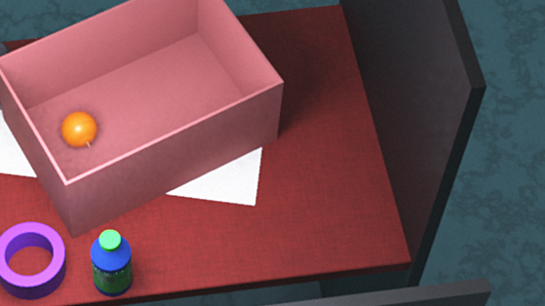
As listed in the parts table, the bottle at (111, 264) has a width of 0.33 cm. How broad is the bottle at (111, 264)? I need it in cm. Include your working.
0.33 cm can't be right, so I'll go by the picture.
Depth ≈ 194.6 cm
Opposite edges: (92, 264), (131, 262)
Size in pixels = √((131 - 92)² + (264 - 262)²) = 39 px
Focal length ≈ 1310 px
Physical size = depth × size in pixels / focal length = 194.6 × 39 / 1310 = 5.8 cm
